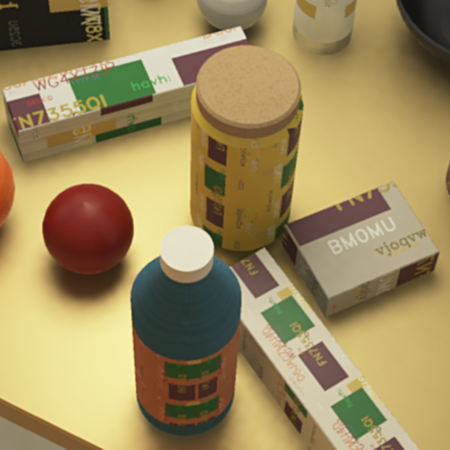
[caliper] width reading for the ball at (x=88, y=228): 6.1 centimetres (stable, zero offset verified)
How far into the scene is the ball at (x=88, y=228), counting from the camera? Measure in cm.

90.6 centimetres

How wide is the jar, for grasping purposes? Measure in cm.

7.1 centimetres

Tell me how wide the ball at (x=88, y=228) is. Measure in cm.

6.1 centimetres

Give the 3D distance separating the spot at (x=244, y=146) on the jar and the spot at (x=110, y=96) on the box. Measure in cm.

17.1 centimetres

